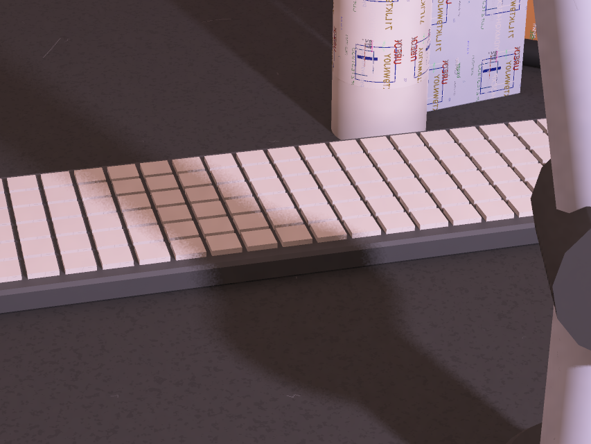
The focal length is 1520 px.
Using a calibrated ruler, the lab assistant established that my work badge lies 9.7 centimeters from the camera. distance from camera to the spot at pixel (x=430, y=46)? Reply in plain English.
The distance between the lens and the spot at pixel (x=430, y=46) is 96.2 centimeters.

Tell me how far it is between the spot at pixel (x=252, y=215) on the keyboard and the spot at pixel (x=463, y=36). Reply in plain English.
The 3D distance between the spot at pixel (x=252, y=215) on the keyboard and the spot at pixel (x=463, y=36) comes to 22.8 centimeters.

